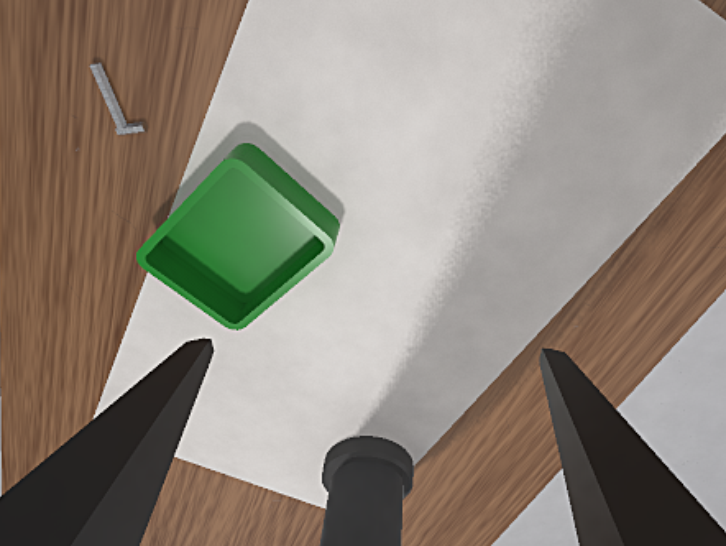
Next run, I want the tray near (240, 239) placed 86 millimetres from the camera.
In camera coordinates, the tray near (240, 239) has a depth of 370 millimetres.
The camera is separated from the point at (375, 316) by 403 millimetres.
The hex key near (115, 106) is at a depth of 322 millimetres.
